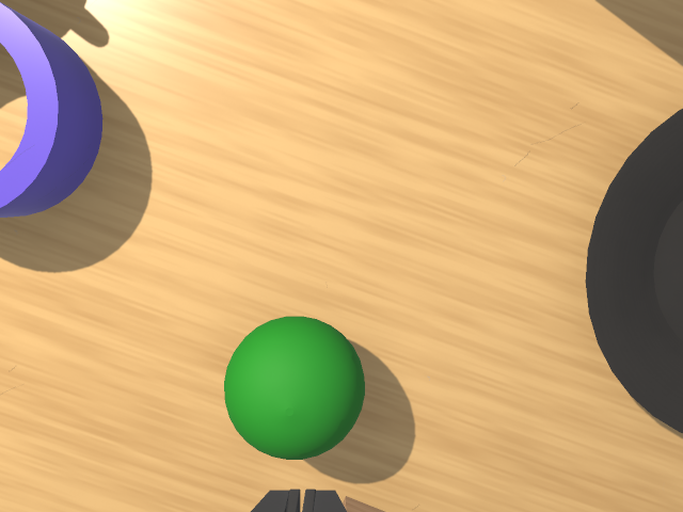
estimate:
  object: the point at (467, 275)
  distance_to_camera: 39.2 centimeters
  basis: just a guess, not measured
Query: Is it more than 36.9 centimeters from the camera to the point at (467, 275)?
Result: nope
